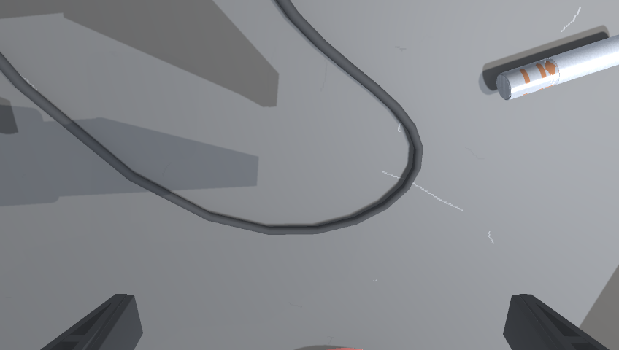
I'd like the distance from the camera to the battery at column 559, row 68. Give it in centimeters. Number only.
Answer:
14
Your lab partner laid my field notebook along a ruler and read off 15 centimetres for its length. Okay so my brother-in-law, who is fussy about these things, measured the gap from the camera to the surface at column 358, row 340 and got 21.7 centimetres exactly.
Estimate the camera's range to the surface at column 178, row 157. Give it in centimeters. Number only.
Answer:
14.7
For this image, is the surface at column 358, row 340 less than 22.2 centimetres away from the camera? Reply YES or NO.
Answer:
YES
